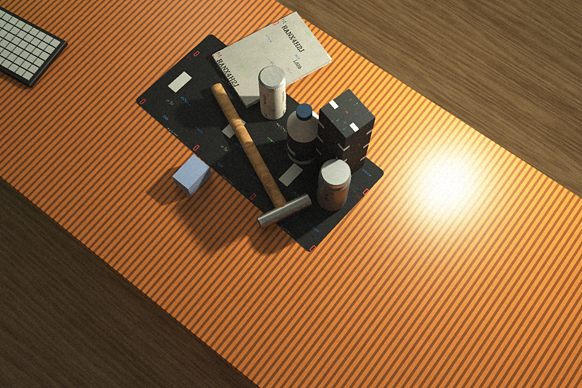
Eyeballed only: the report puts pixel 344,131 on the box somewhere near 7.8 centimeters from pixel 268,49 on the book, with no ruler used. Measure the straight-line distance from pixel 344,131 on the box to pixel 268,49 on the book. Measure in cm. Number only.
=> 38.8
